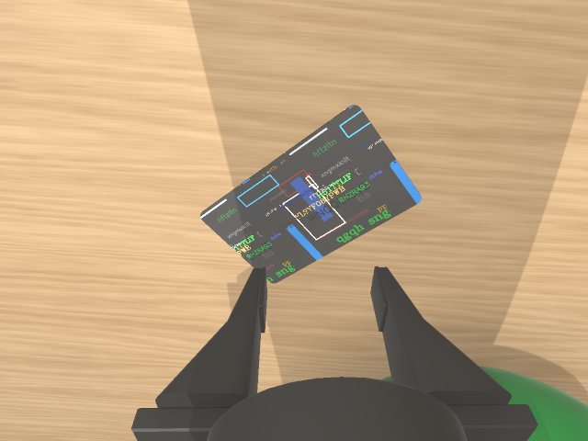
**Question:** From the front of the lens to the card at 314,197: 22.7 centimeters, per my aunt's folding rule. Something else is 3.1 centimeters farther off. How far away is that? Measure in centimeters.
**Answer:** 25.8 centimeters

